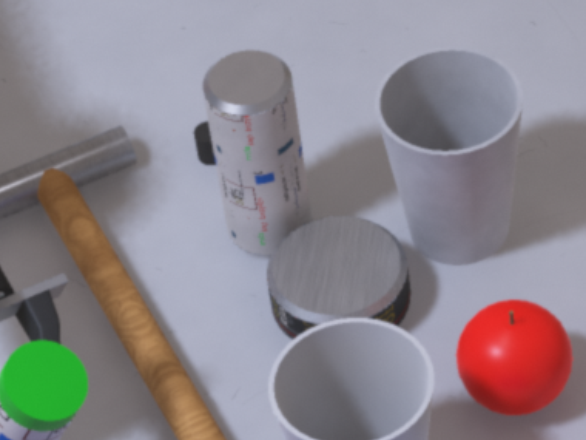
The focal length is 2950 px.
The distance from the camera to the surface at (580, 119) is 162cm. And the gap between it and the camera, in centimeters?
162cm.
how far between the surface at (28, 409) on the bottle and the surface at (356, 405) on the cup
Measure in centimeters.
19cm.
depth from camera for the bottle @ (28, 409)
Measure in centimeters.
134cm.
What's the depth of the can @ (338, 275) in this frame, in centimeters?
152cm.
